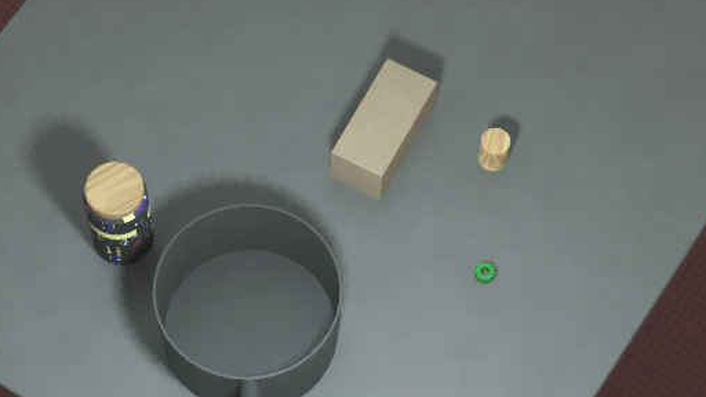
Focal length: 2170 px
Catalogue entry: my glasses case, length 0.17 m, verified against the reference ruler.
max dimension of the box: 0.15 m.
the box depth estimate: 2.41 m.
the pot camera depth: 2.39 m.
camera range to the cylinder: 2.42 m.
